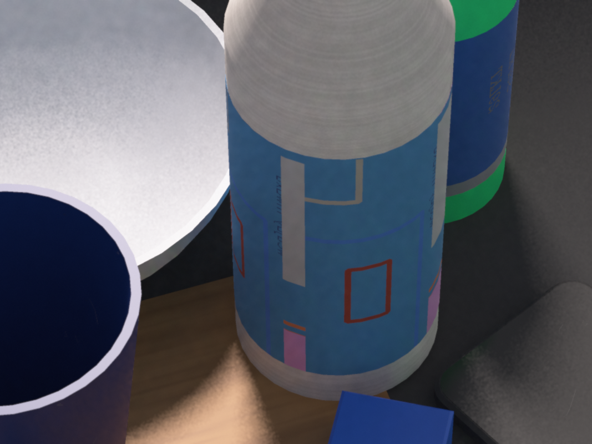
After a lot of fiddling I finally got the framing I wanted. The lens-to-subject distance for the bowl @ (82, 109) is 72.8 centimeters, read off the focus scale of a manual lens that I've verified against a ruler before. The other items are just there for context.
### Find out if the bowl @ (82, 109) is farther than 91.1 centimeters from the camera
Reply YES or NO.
NO

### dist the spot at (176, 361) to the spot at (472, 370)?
7.6 centimeters

